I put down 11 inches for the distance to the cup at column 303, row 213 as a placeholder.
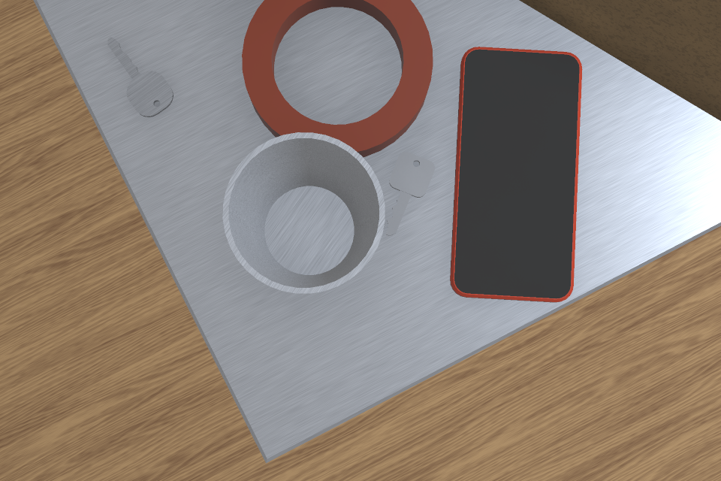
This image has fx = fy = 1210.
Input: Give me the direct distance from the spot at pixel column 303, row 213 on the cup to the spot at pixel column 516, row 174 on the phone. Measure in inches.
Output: About 5 inches.
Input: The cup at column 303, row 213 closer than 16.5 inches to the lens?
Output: Nope.
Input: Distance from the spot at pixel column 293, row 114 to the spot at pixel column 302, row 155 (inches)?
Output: About 1.9 inches.
